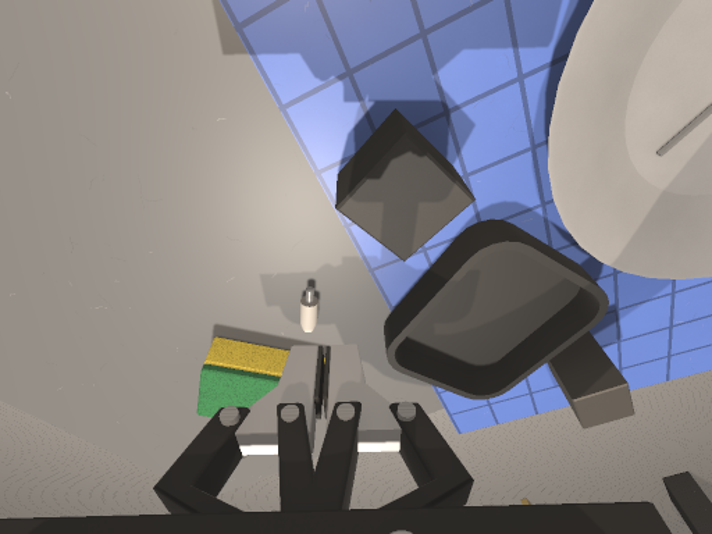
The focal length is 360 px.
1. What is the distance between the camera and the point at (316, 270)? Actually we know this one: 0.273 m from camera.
0.273 m
